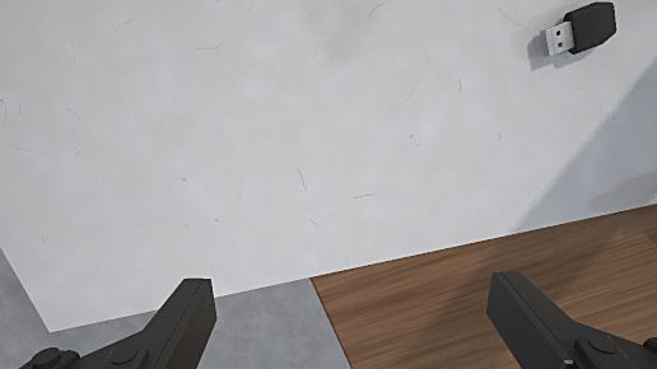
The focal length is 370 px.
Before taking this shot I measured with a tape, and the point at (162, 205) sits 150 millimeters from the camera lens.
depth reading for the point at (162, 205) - 150 millimeters.
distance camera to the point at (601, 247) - 160 millimeters.
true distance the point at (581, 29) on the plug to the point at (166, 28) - 143 millimeters.
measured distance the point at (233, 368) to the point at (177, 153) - 866 millimeters.
